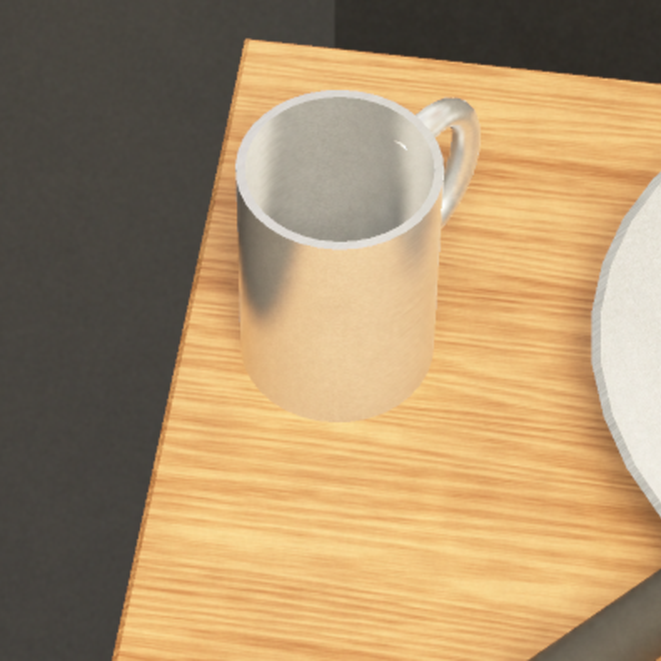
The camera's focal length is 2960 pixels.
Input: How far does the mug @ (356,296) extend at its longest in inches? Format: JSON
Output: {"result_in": 4.4}
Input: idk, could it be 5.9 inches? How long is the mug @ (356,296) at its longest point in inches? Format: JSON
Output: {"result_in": 4.4}
